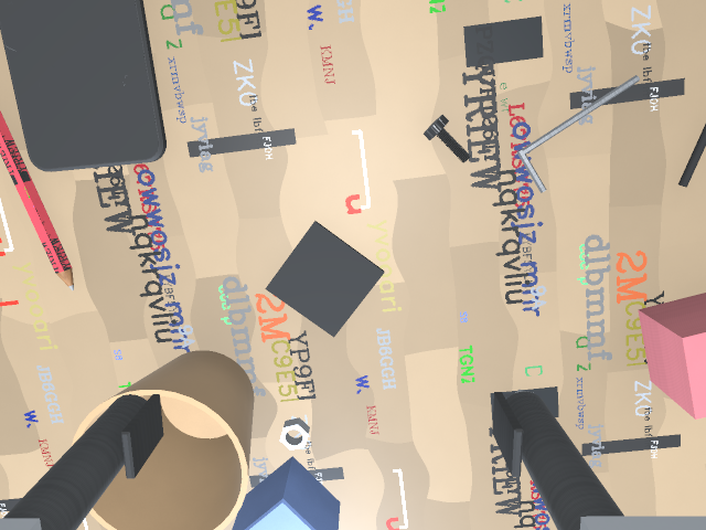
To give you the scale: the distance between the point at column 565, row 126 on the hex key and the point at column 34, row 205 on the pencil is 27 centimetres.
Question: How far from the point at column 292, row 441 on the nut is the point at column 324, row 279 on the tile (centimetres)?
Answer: 9.6

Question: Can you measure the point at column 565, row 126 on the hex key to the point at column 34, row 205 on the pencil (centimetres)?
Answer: 27

